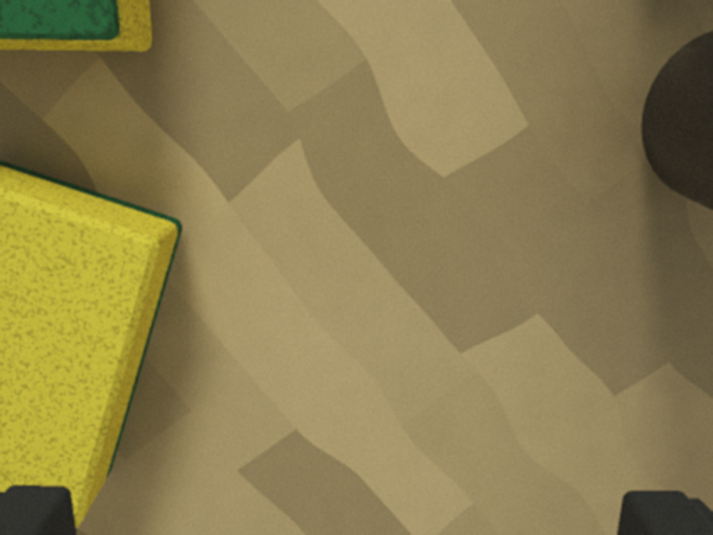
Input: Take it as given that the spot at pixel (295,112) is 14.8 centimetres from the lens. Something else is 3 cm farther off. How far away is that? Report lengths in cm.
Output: 17.8 cm
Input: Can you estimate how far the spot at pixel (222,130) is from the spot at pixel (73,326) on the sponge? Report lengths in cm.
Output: 5.7 cm
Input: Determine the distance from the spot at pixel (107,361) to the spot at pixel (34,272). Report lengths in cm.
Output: 2.5 cm
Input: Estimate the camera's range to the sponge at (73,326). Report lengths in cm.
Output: 13.3 cm
